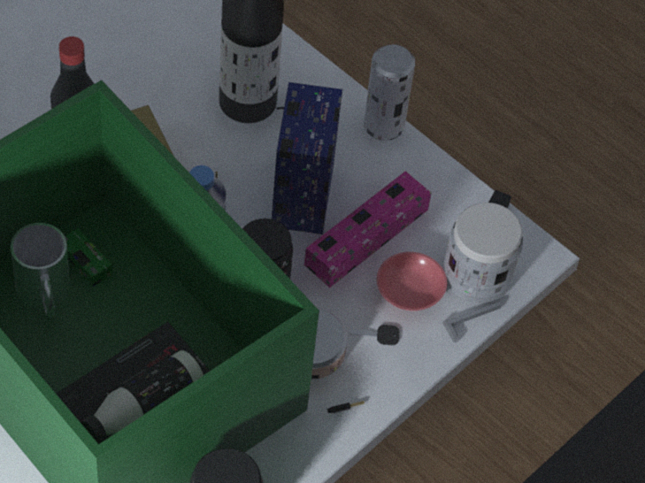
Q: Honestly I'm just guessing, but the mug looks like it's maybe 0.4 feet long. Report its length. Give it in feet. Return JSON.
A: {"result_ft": 0.3}
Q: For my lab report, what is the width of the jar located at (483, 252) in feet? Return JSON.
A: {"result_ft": 0.3}
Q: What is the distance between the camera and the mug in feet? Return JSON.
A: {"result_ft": 7.9}
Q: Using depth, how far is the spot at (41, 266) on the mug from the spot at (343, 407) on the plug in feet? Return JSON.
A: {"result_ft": 1.4}
